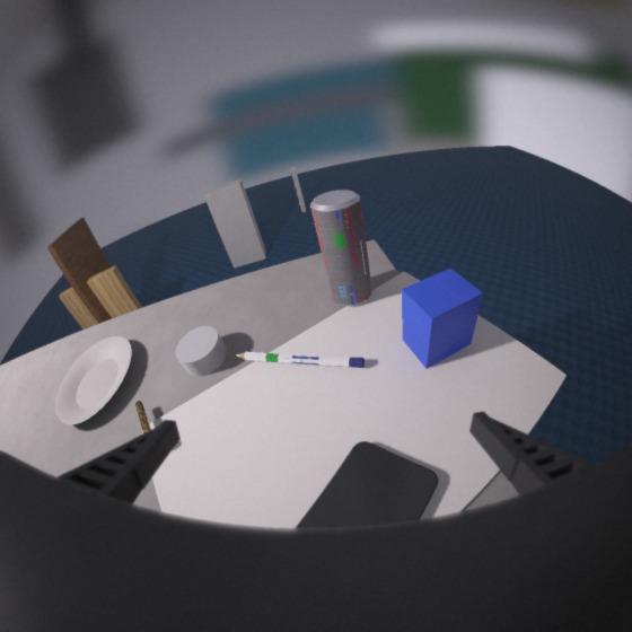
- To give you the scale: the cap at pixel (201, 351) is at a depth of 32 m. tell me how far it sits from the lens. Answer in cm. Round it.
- I think there's been a mix-up: it looks like 32cm, not 32 m.
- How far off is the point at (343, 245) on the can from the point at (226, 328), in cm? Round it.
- Around 20cm
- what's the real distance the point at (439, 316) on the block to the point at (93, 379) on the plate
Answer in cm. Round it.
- Around 48cm
